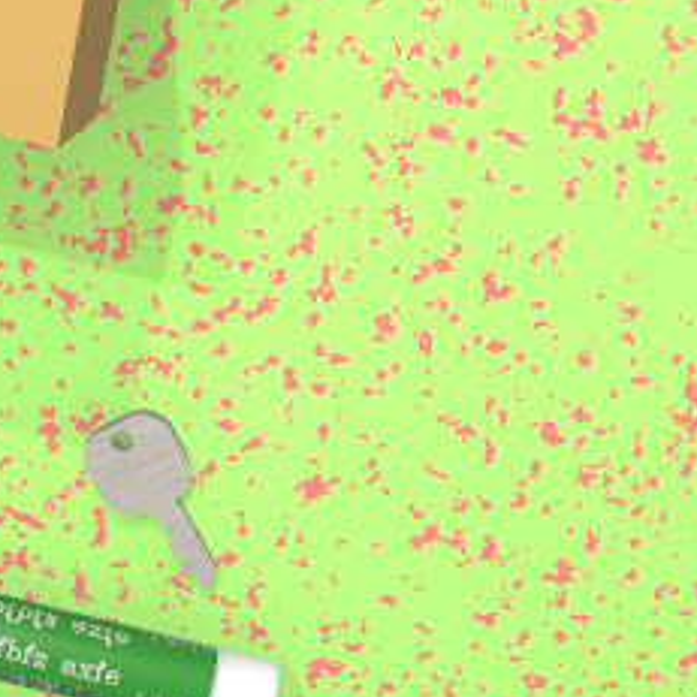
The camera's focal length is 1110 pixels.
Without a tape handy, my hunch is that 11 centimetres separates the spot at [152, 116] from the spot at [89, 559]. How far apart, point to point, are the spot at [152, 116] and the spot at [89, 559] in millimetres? 84 mm
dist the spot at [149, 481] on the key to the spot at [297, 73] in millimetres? 76 mm
